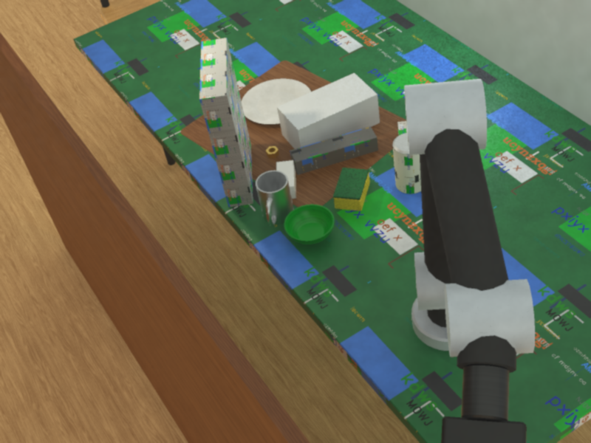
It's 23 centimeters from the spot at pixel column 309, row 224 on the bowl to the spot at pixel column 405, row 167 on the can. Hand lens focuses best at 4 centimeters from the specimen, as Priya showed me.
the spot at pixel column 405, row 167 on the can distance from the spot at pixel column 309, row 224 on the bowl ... 23 centimeters
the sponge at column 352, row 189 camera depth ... 180.5 centimeters
